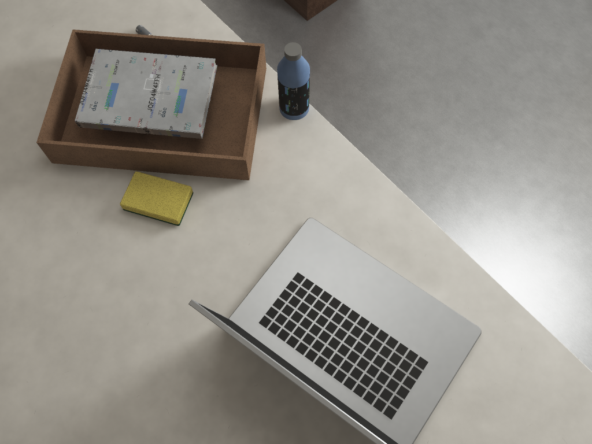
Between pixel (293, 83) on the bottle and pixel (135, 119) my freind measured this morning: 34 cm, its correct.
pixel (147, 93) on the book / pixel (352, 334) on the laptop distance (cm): 65.9
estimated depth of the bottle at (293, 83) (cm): 125.7
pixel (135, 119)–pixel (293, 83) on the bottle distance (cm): 34
